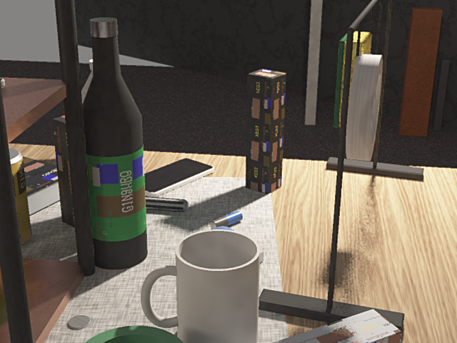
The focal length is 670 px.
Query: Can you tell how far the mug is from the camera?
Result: 642 mm
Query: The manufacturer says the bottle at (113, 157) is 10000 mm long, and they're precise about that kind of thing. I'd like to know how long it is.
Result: I think there's been a mix-up: it looks like 304 mm, not 10000 mm.
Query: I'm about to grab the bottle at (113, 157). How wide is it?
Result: 66 mm
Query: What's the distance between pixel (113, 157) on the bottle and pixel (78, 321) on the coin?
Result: 189 mm
